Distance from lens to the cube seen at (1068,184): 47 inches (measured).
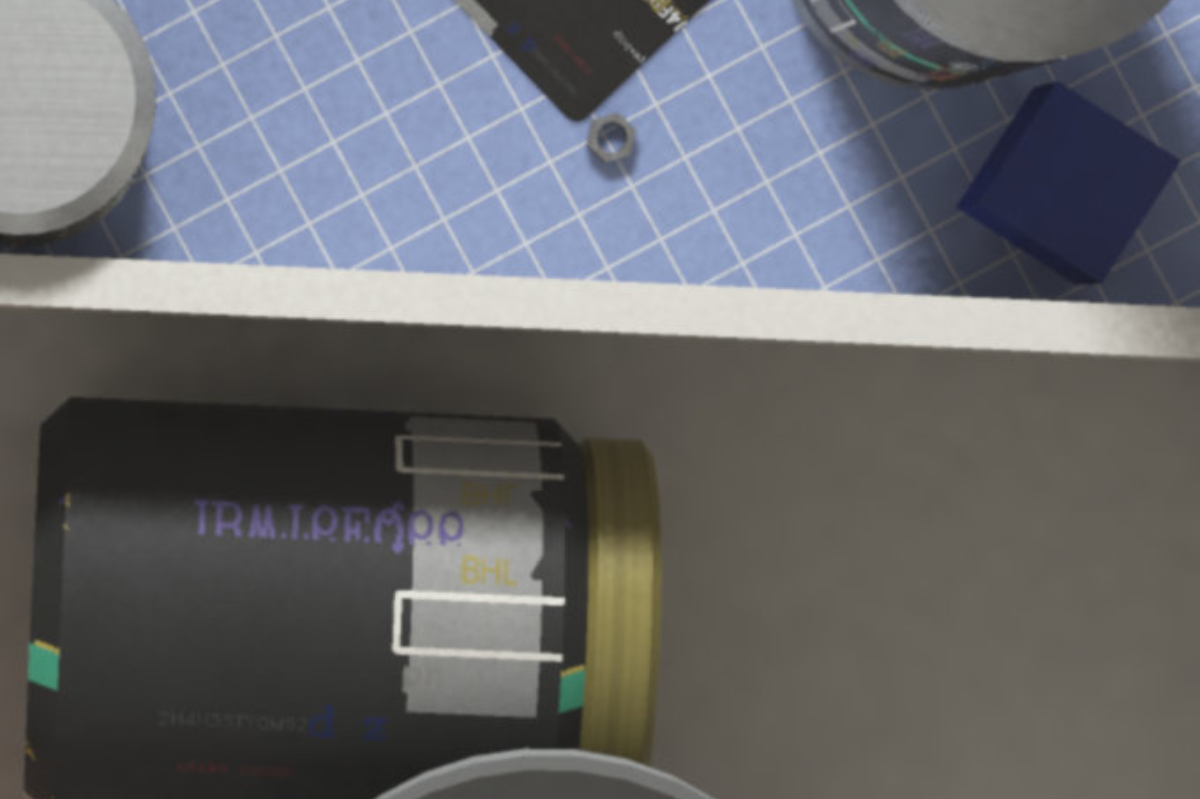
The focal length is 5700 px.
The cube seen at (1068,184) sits 47 inches from the camera.
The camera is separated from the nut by 48 inches.
